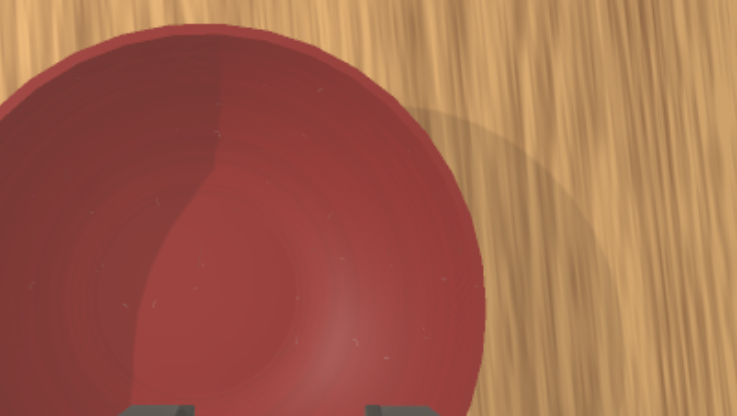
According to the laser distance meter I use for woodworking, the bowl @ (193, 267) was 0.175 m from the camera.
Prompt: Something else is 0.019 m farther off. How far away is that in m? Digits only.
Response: 0.194

